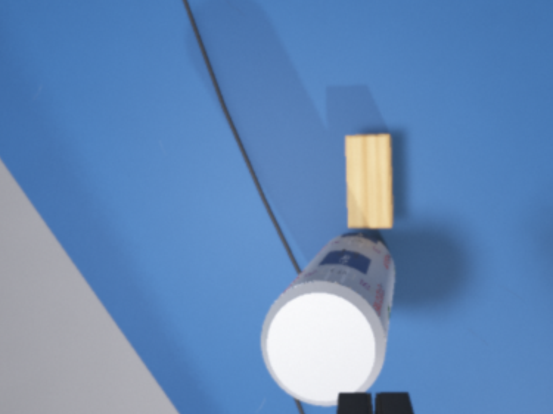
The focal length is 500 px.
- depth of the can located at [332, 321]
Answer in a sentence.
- It's 21 centimeters away.
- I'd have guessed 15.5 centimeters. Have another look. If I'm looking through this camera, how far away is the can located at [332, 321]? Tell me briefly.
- 21 centimeters from the camera.
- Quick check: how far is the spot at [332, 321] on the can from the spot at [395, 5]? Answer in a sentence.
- They're about 21.4 centimeters apart.
